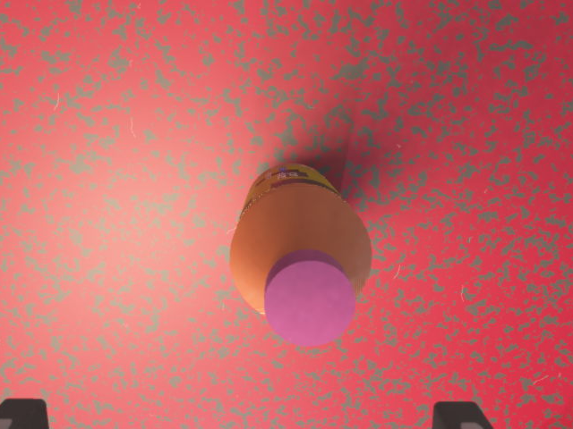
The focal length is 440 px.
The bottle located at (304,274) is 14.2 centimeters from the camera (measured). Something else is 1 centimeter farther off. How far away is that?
15.2 centimeters

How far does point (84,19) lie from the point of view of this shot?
Around 27 centimeters

